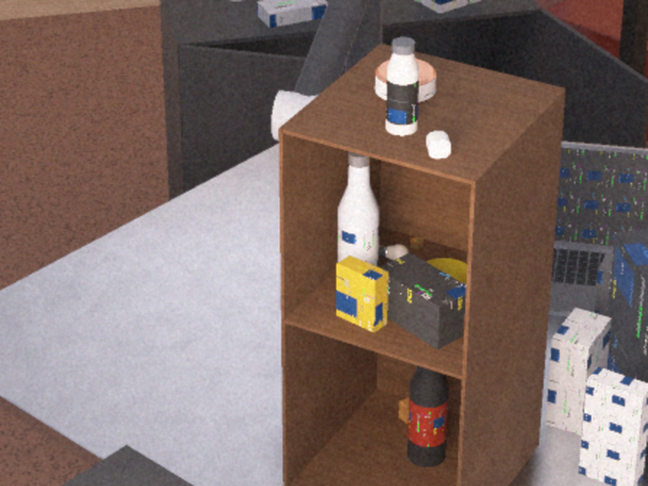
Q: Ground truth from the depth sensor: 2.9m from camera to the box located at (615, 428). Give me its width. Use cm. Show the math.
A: Depth ≈ 290.0 cm (as stated)
Endpoints: (583, 426), (646, 433)
Span in pixels = √((646 − 583)² + (433 − 426)²) = 63 px
Focal length ≈ 1930 px
True span = depth × span in pixels ÷ focal length = 290.0 × 63 ÷ 1930 = 9.5 cm
